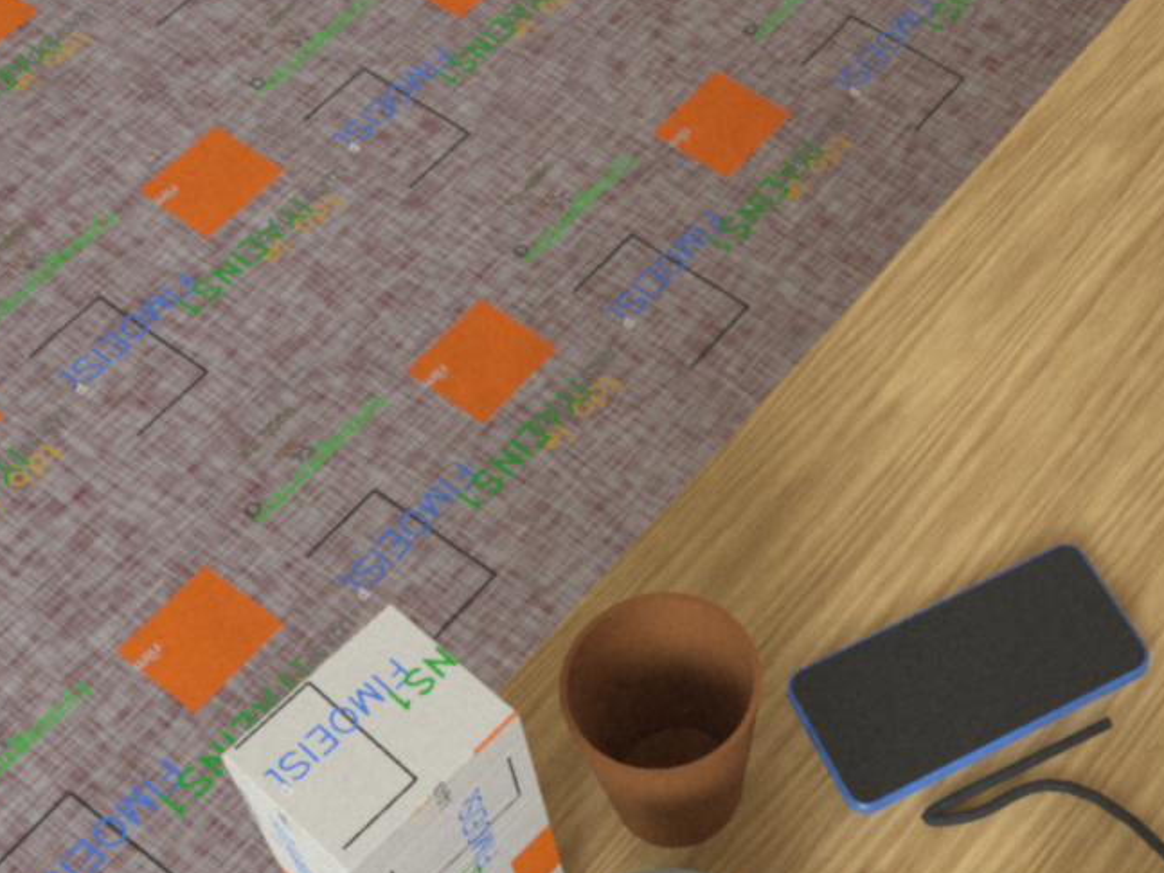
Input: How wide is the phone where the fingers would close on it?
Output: 7.3 centimeters
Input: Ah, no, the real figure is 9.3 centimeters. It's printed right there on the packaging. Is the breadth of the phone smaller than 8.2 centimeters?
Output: no
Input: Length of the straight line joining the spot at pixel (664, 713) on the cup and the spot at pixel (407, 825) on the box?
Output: 28.9 centimeters
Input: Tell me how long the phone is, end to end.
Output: 19.5 centimeters
